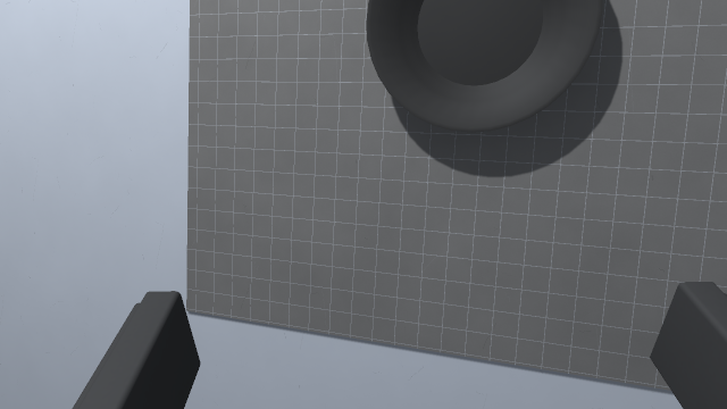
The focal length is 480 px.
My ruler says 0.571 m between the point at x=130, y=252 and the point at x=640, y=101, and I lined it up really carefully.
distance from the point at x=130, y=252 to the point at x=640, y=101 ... 0.571 m.
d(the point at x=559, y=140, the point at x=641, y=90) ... 0.076 m.
